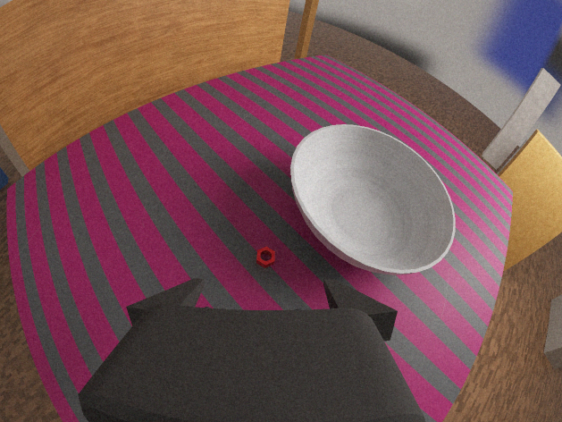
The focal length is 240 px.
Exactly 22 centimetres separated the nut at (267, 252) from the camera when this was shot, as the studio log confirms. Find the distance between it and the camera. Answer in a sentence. The camera depth at the nut at (267, 252) is 22 centimetres.
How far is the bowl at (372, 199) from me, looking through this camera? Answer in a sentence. In camera coordinates, the bowl at (372, 199) has a depth of 27.5 centimetres.
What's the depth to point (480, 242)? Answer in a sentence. The distance from the camera to point (480, 242) is 26.9 centimetres.
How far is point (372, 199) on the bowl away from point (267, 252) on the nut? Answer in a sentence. The direct distance between point (372, 199) on the bowl and point (267, 252) on the nut works out to 14.1 centimetres.
